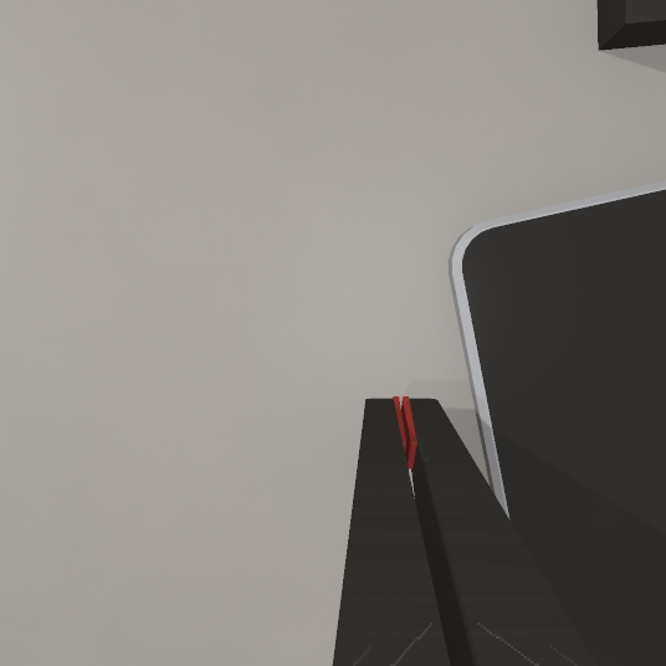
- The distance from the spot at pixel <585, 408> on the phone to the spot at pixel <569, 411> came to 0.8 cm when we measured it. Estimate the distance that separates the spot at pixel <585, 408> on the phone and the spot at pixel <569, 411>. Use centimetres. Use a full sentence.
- The distance from the spot at pixel <585, 408> on the phone to the spot at pixel <569, 411> is 0.8 cm.
